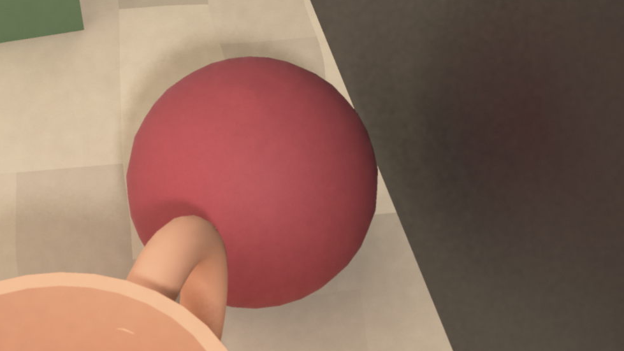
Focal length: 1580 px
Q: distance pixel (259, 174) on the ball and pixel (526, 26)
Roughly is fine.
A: Approximately 8 cm
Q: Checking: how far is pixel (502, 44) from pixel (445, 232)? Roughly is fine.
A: Approximately 8 cm
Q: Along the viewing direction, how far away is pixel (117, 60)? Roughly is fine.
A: Approximately 42 cm
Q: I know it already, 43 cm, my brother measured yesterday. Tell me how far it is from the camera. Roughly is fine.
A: 43 cm
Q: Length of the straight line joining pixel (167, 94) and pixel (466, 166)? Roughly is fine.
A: Approximately 7 cm
